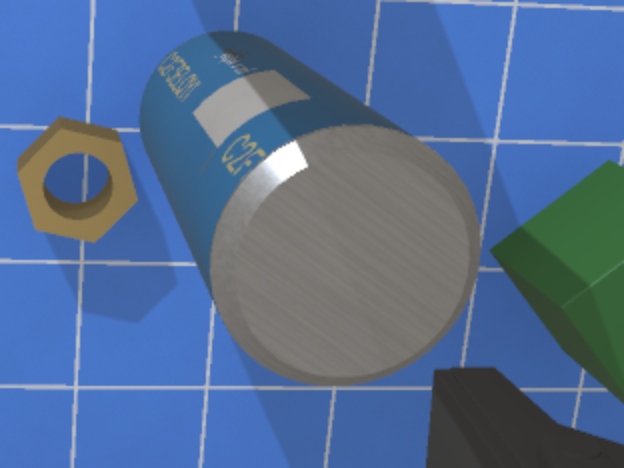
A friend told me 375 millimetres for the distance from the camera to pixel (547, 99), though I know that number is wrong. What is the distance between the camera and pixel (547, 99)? 349 millimetres
